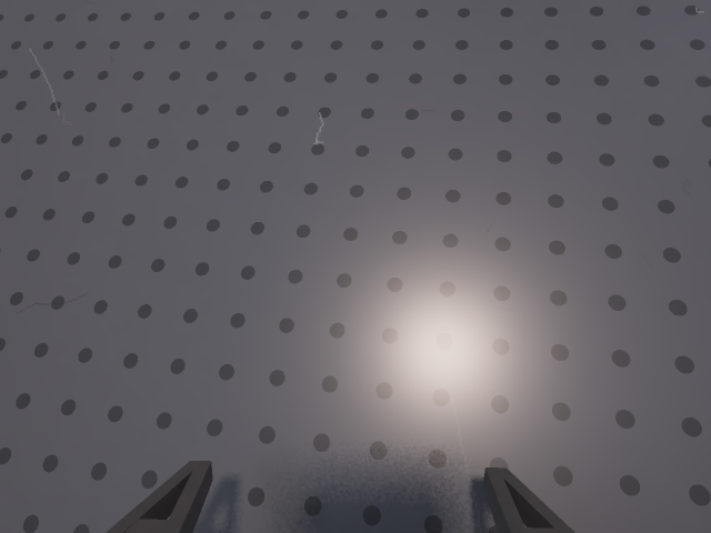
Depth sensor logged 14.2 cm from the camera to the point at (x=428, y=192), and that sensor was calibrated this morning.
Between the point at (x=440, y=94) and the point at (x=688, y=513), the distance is 13.5 cm.
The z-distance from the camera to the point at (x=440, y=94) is 15.4 cm.
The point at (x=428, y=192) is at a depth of 14.2 cm.
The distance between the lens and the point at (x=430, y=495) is 11.3 cm.
